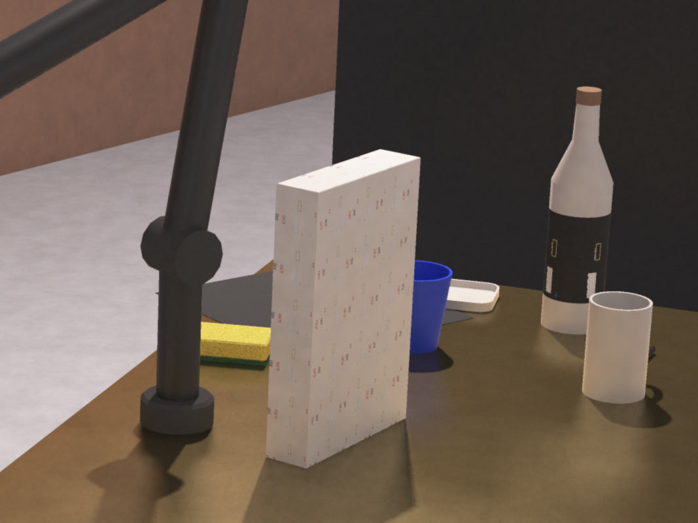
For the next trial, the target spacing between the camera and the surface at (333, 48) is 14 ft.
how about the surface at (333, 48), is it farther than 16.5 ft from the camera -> Yes.
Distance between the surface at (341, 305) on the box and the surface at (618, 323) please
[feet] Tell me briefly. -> They're about 1.2 ft apart.
